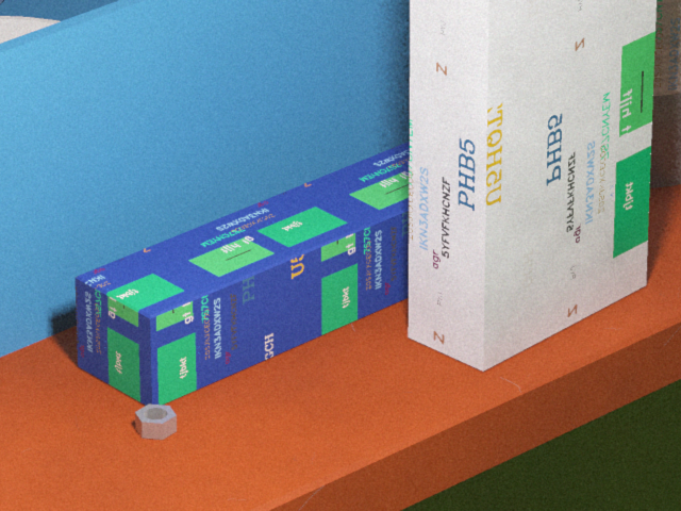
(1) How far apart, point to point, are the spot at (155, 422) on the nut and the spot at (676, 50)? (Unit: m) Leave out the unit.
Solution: 0.28
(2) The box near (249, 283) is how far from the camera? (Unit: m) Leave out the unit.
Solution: 1.49
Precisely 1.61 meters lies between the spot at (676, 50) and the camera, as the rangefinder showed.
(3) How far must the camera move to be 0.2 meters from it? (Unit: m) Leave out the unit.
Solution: 1.41
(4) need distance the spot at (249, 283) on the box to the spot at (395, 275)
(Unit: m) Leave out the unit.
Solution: 0.07
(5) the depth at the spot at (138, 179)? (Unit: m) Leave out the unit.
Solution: 1.53
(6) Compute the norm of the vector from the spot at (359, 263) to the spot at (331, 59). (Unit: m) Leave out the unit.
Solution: 0.09
